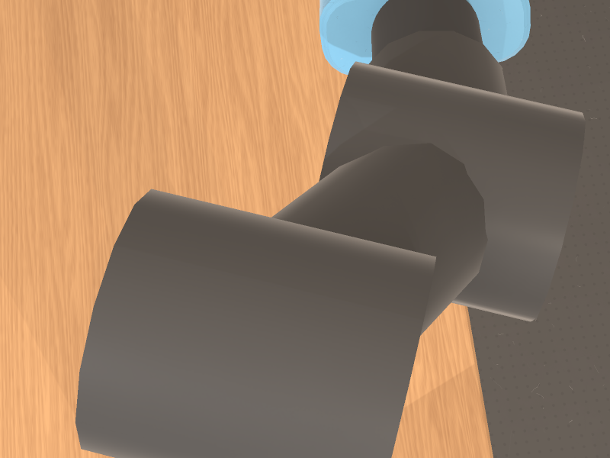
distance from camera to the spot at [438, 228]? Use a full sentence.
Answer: The camera sees the spot at [438, 228] at a depth of 422 millimetres.
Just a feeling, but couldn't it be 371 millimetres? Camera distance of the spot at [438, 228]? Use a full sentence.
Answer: The spot at [438, 228] has a depth from the camera of 422 millimetres.
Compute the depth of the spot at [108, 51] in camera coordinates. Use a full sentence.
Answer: The camera sees the spot at [108, 51] at a depth of 880 millimetres.
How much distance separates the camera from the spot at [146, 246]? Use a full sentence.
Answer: The range from the camera to the spot at [146, 246] is 356 millimetres.
